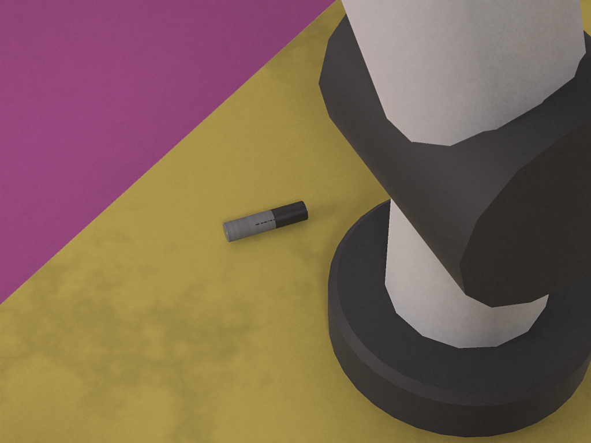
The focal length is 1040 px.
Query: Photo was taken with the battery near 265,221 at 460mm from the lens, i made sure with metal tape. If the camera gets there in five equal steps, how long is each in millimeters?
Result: 92 mm
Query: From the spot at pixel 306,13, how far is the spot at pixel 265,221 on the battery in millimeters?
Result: 1185 mm
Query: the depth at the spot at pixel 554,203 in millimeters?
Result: 307 mm
